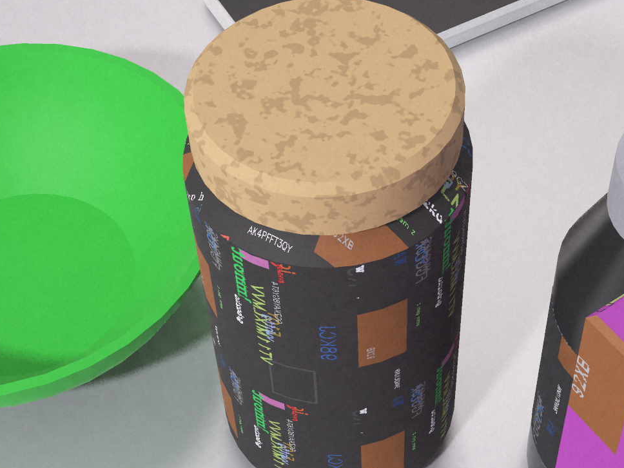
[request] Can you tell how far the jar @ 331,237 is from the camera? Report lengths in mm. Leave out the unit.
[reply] 255
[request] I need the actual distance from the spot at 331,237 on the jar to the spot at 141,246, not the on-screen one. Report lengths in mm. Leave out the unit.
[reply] 137
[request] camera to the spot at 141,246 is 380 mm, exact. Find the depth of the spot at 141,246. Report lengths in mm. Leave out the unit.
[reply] 380
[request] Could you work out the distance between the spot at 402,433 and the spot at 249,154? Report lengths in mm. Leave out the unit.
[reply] 95
